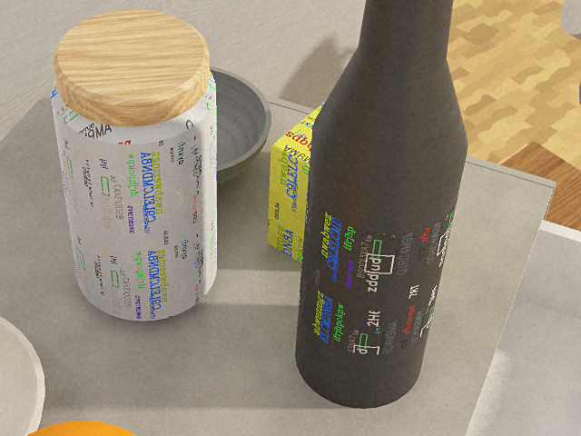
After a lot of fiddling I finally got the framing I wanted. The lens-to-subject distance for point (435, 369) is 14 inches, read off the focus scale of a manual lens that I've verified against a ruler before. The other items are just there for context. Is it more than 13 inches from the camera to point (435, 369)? Yep.
